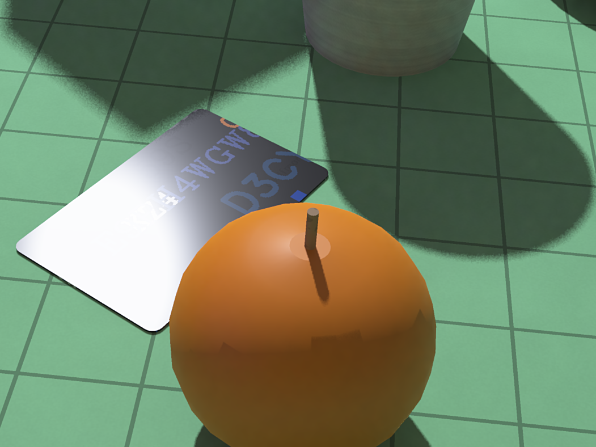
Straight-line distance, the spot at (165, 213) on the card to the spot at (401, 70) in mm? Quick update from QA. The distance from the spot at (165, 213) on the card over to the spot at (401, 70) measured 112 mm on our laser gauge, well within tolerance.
112 mm
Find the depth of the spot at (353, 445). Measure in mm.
238 mm
